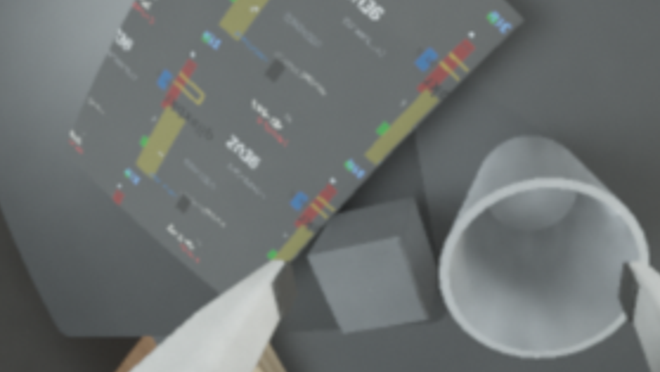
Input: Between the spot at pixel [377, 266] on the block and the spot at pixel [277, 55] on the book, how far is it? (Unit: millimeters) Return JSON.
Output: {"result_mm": 106}
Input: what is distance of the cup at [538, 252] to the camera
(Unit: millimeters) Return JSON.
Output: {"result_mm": 229}
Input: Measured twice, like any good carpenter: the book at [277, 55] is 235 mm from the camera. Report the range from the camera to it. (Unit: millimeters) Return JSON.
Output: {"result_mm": 235}
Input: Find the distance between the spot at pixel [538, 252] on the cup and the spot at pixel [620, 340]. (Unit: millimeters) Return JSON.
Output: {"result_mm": 96}
